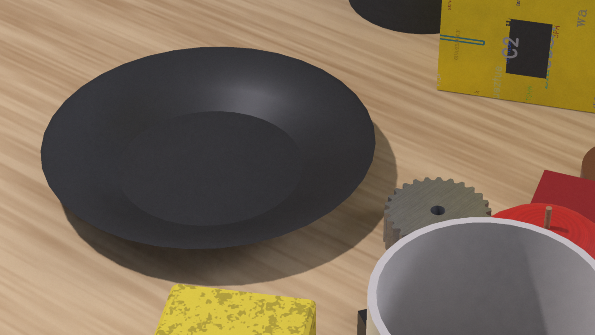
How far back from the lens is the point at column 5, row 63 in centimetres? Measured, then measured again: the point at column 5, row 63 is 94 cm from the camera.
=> 94 cm
